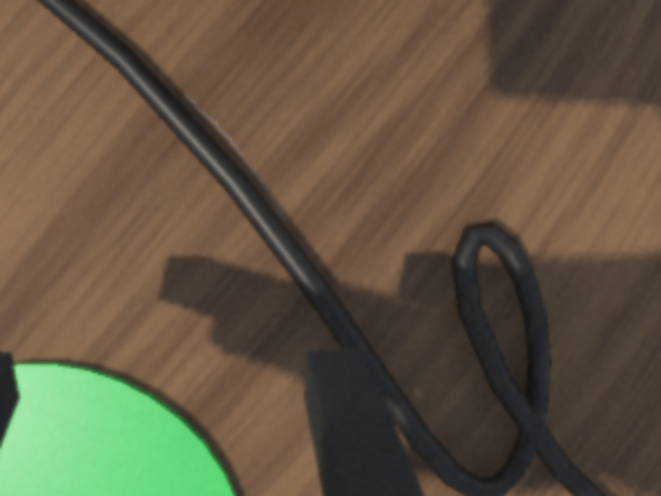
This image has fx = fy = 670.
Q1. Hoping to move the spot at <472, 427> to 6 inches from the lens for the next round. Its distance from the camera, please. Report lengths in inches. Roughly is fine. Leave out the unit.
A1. 7

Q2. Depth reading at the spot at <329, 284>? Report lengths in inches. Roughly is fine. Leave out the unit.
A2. 6

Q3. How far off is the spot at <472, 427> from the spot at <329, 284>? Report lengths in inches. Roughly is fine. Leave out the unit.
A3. 2

